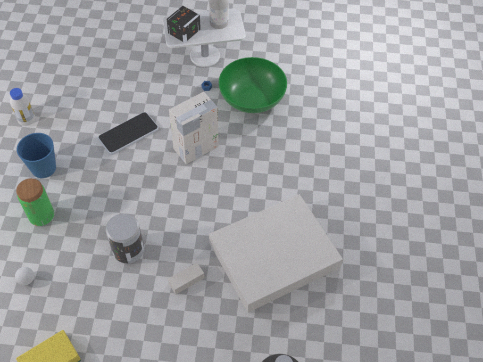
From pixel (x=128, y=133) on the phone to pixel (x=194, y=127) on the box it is 23 cm.
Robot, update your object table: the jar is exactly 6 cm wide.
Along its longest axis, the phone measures 15 cm.
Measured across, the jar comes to 6 cm.
